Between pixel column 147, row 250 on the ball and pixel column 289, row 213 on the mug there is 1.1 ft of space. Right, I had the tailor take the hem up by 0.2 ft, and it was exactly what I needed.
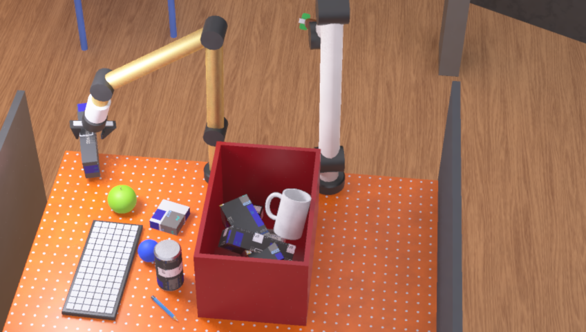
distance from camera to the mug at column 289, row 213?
approx. 7.6 ft
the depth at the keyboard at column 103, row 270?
approx. 8 ft
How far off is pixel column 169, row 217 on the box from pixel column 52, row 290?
approx. 1 ft
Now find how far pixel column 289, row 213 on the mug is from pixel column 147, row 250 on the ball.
1.1 ft
